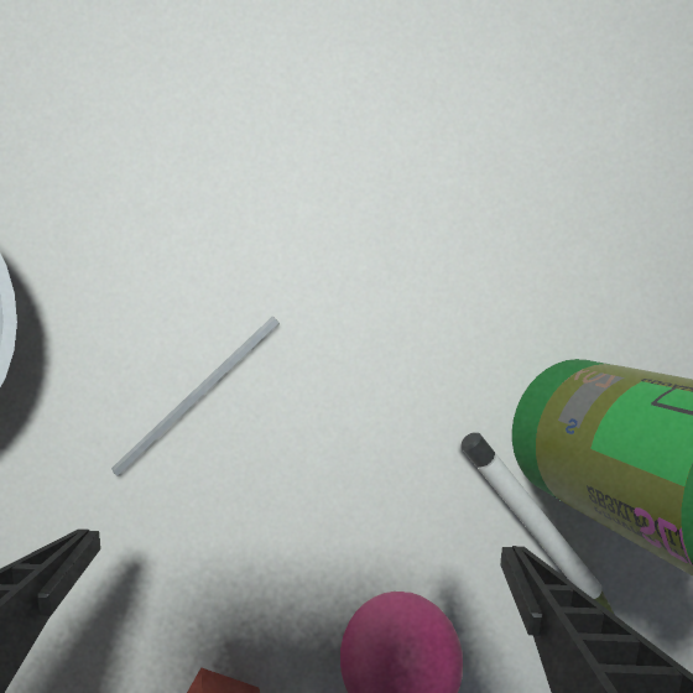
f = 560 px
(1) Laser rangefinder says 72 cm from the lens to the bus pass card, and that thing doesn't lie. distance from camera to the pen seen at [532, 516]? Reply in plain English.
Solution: In camera coordinates, the pen seen at [532, 516] has a depth of 20.6 cm.
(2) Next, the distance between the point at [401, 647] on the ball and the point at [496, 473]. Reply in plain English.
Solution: The Euclidean distance from the point at [401, 647] on the ball to the point at [496, 473] measures 6.6 cm.
